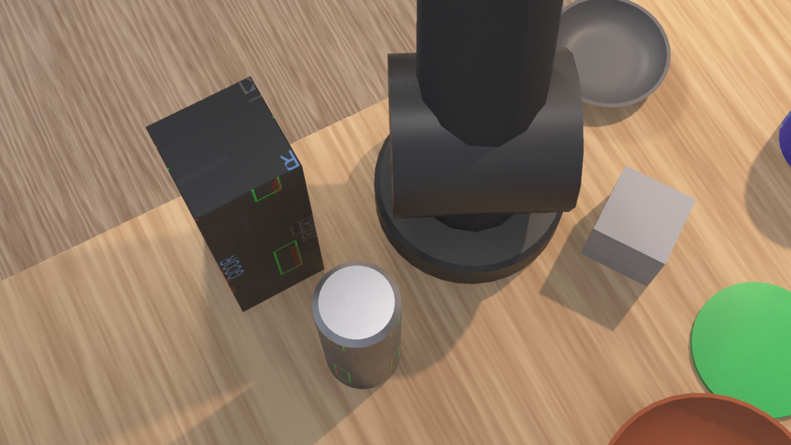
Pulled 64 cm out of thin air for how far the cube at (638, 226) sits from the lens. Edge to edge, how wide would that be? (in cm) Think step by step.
Depth ≈ 71.2 cm
Edges: (603, 209), (674, 244)
Apparent size = √((674 − 603)² + (244 − 209)²) = 79 px
Focal length ≈ 1040 px
Actual size = depth × apparent size ÷ focal length = 71.2 × 79 ÷ 1040 = 5.4 cm
